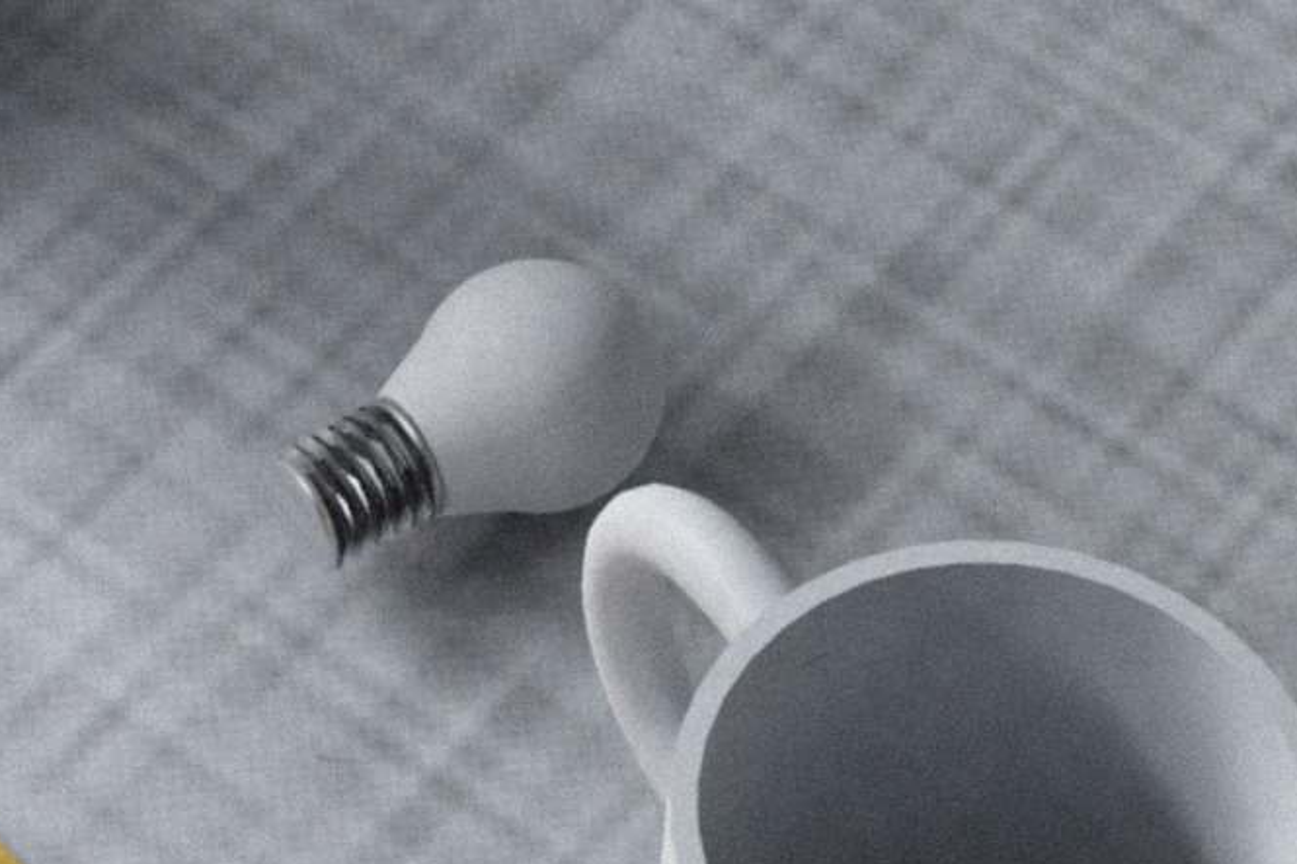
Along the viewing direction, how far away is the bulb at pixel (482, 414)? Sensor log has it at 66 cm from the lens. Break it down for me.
Depth ≈ 66.0 cm (as stated)
So the depth is 66.0 cm.
